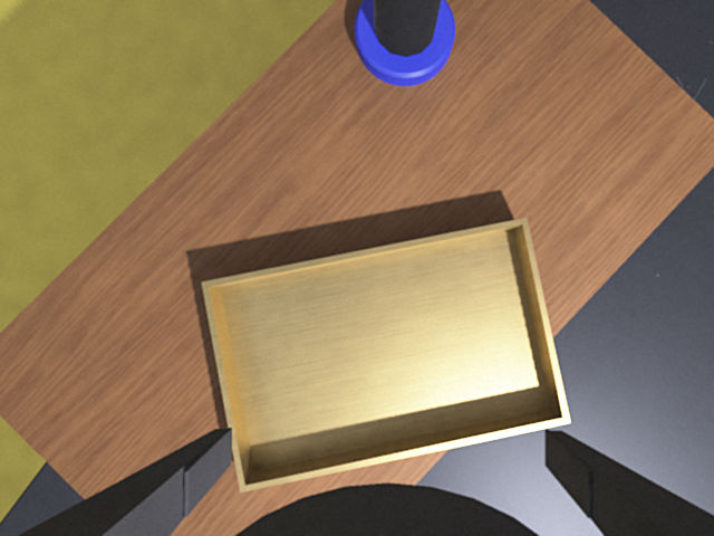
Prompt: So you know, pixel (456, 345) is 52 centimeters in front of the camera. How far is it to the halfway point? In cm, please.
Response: 26 centimeters

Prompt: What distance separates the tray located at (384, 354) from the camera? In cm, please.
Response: 52.4 centimeters

